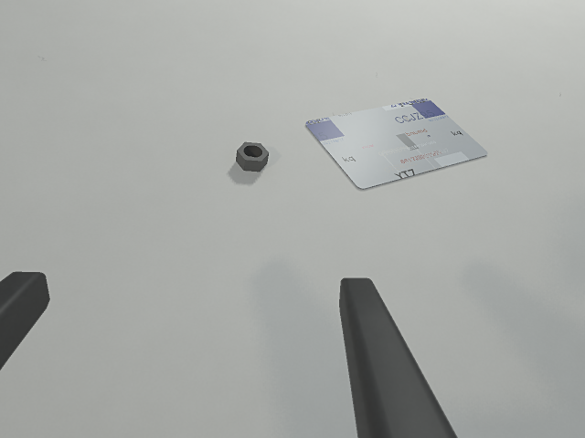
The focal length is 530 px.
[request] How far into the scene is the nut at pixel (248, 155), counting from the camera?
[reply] About 248 mm.
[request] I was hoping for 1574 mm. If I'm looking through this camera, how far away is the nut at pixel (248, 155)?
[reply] About 248 mm.
